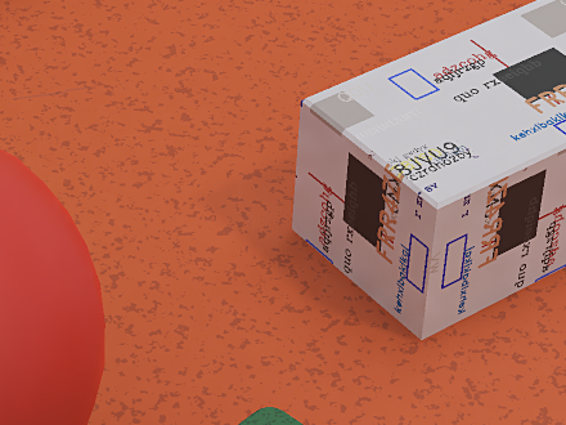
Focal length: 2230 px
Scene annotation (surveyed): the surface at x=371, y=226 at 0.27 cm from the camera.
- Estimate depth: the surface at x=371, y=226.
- It looks closer to 46.4 cm, so I'd double-check that 0.27 cm.
